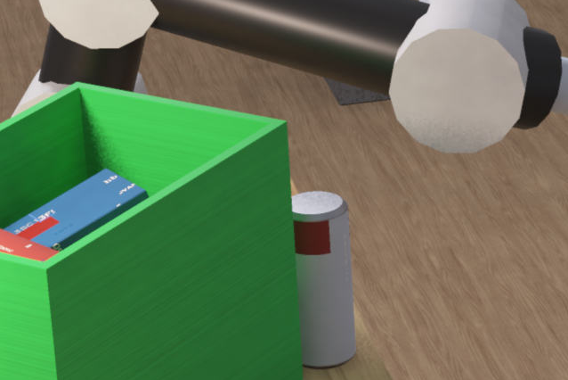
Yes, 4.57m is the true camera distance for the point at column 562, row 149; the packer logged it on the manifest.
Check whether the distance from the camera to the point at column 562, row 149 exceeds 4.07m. Yes.
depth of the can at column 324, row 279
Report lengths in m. 2.09m.
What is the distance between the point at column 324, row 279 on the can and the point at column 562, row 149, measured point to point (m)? 2.52m.
